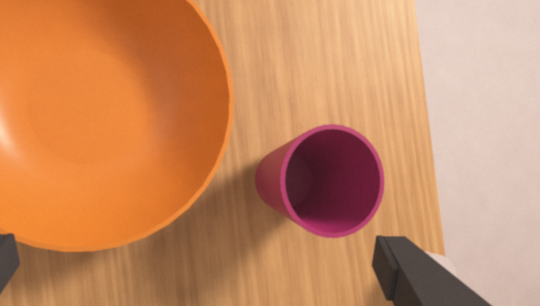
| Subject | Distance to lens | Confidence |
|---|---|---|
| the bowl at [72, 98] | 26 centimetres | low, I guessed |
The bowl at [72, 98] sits 32.7 centimetres from the camera.
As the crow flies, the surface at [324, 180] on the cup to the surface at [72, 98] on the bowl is 19.2 centimetres.
